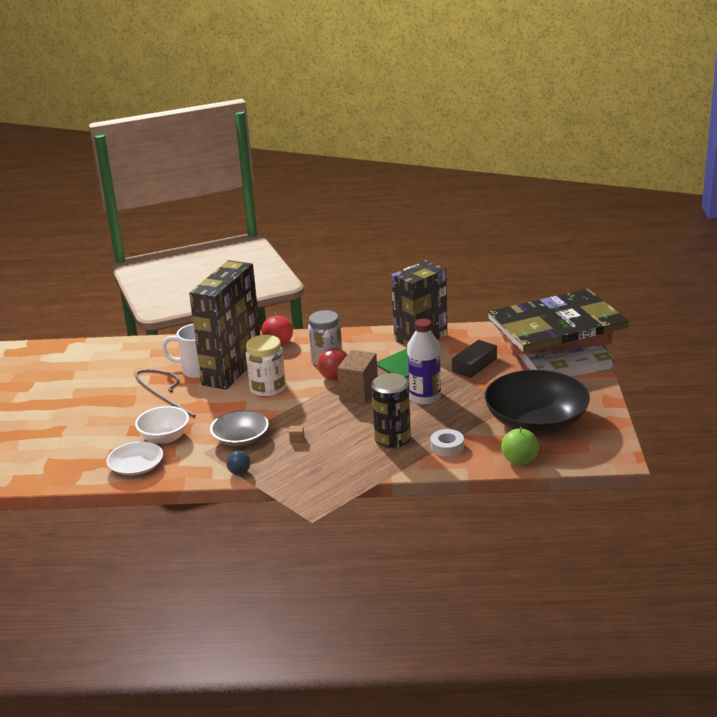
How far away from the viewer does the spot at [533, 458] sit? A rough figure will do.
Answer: The camera is 205 cm from the spot at [533, 458].
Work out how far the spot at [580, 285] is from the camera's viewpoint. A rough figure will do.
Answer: The depth is 403 cm.
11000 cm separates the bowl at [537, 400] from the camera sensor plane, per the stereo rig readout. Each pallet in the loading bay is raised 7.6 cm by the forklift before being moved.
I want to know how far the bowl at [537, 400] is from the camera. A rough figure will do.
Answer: It looks closer to 223 cm, so I'd double-check that 11000 cm.
